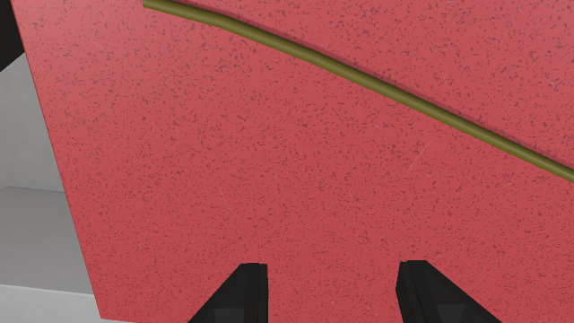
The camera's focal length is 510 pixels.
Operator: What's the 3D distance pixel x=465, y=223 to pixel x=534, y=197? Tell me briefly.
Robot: About 3.9 cm.
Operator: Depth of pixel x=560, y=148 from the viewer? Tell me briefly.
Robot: It's roughly 25.2 cm from the lens.
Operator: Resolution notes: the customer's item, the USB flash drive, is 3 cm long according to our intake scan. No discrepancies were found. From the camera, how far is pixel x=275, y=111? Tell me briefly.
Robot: The camera is 25.6 cm from pixel x=275, y=111.
